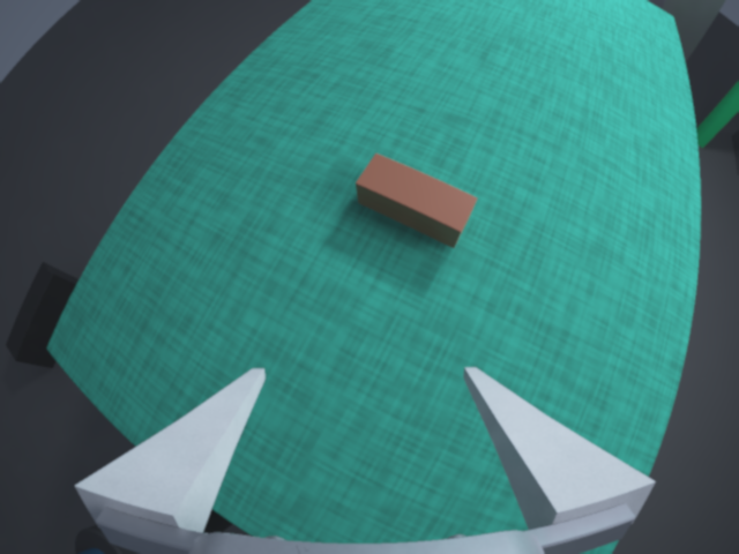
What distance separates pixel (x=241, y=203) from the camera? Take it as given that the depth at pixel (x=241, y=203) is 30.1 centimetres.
30.1 centimetres.
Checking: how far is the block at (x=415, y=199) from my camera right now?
~25.8 centimetres.
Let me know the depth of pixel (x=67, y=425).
~80.4 centimetres.
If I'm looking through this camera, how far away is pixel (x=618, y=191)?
~28.8 centimetres.
